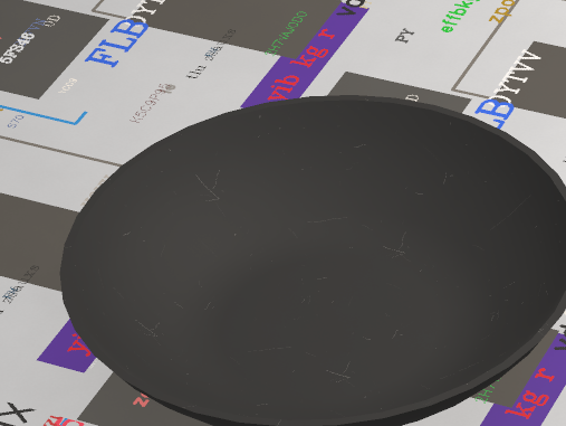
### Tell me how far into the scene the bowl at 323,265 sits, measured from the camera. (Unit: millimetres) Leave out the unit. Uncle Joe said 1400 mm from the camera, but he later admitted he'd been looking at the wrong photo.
1076

